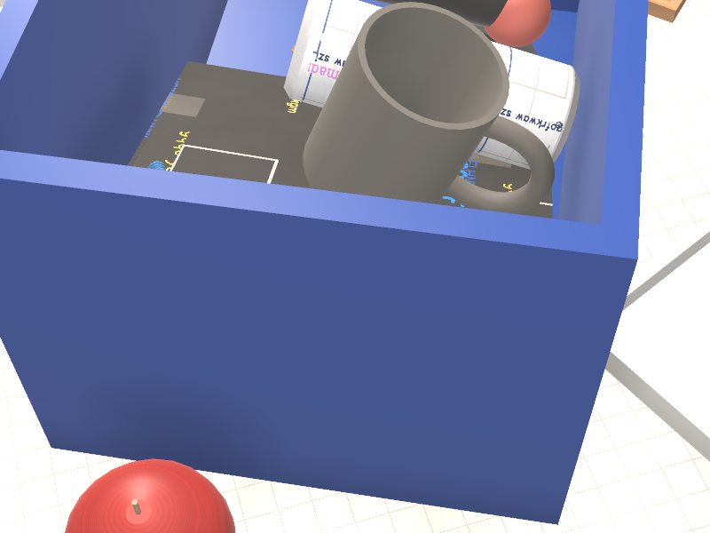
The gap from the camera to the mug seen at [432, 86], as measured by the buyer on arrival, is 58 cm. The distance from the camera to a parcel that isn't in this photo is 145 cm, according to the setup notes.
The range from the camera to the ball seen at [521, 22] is 78 cm.
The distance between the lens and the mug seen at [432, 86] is 58 cm.
